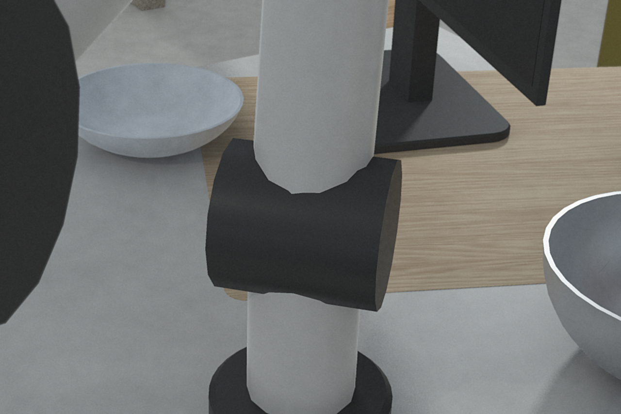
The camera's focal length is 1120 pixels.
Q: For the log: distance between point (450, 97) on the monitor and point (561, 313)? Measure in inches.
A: 16.9 inches
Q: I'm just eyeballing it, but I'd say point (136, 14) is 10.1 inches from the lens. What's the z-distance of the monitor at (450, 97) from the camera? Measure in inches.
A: 43.1 inches
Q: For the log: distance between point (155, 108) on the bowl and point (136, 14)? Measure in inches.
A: 118.4 inches
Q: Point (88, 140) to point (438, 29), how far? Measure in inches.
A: 13.5 inches
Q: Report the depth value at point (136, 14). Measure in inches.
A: 156.1 inches
